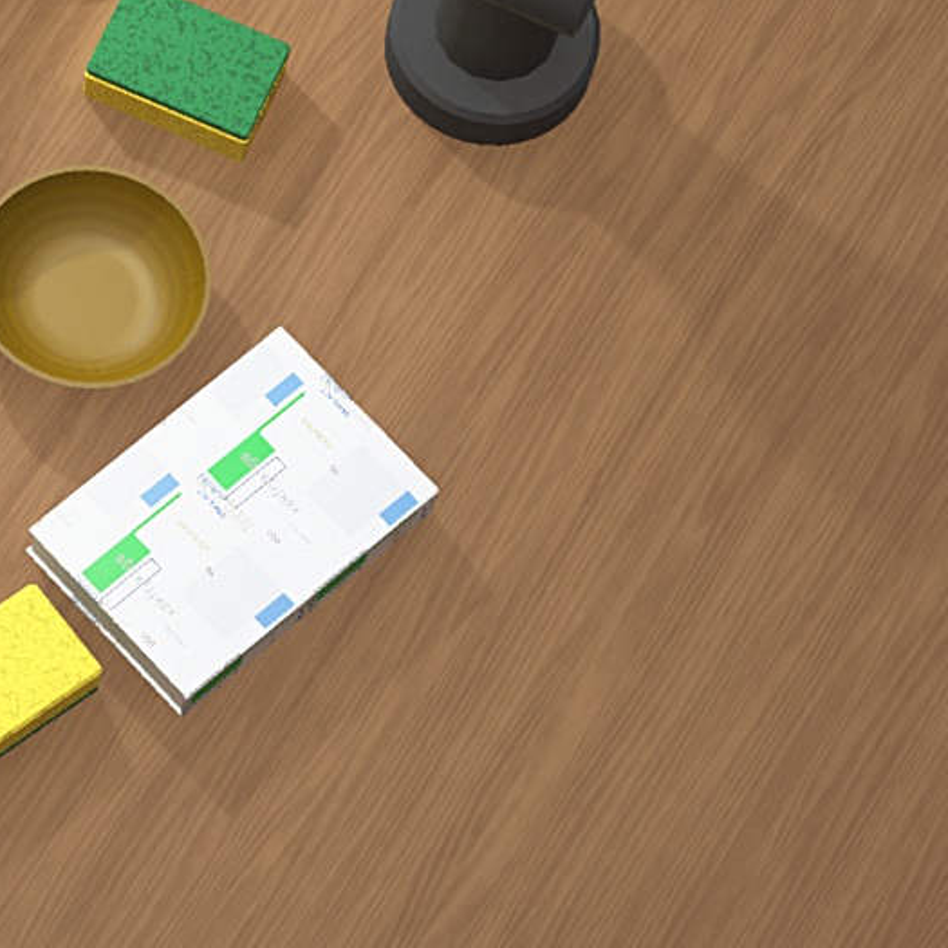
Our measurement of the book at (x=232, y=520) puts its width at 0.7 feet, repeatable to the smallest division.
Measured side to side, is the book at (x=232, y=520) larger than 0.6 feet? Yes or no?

yes

